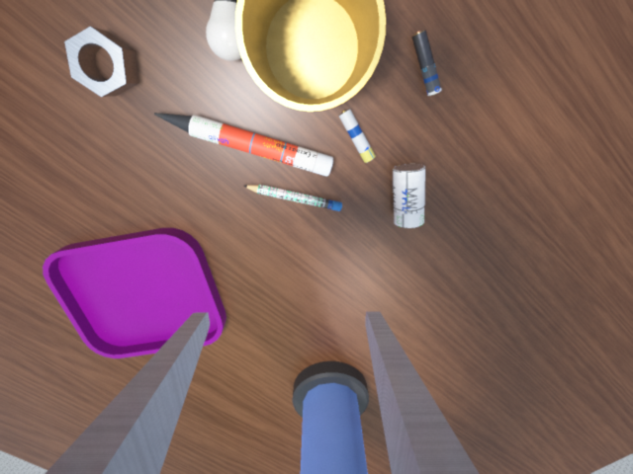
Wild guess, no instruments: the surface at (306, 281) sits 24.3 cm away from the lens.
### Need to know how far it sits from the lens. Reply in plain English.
Measured from the camera, the surface at (306, 281) is 33.4 cm away.

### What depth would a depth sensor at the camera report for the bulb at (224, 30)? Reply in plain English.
The bulb at (224, 30) is at a depth of 21.6 cm.

